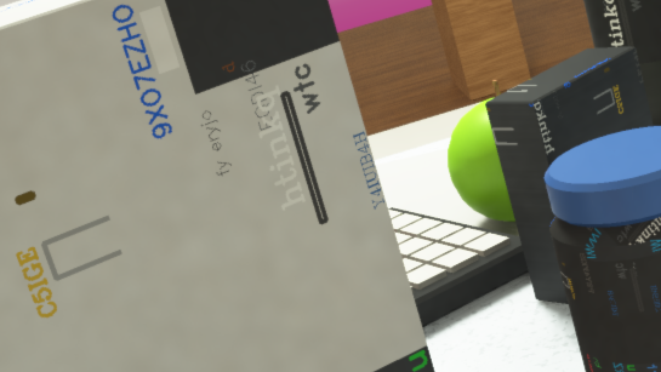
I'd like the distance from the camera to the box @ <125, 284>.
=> Approx. 16.5 inches.
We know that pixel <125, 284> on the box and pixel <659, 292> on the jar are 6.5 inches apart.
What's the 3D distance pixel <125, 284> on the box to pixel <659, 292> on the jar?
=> 6.5 inches.
